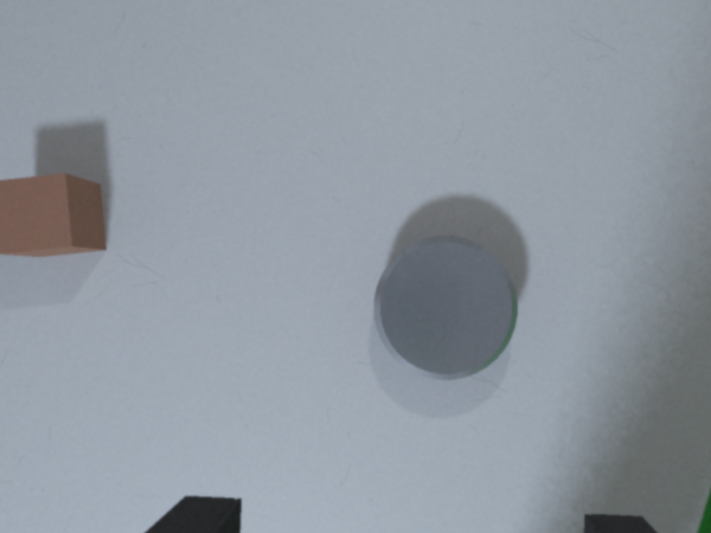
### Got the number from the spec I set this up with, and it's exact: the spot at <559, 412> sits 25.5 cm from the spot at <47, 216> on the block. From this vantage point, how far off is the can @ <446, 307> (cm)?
29.4 centimeters

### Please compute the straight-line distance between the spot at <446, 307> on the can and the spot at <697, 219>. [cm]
13.6 centimeters

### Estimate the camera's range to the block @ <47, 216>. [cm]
30.5 centimeters

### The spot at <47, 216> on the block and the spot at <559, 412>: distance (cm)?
25.5 centimeters

